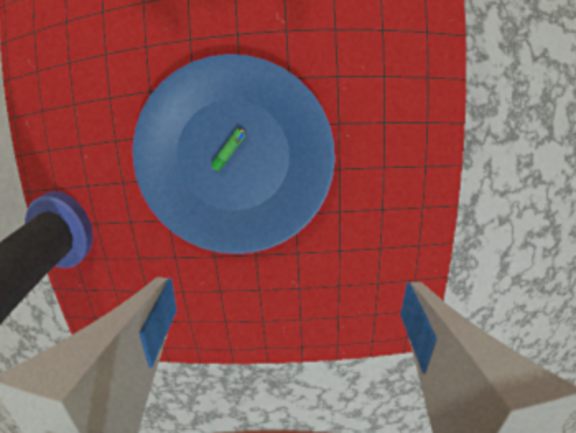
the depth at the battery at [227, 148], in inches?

Approximately 13 inches

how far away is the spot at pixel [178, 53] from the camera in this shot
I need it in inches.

Approximately 12.1 inches

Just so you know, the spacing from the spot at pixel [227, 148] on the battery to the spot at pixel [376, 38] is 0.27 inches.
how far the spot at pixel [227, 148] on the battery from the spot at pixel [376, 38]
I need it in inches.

0.27 inches can't be right. It looks like about 6.8 inches.

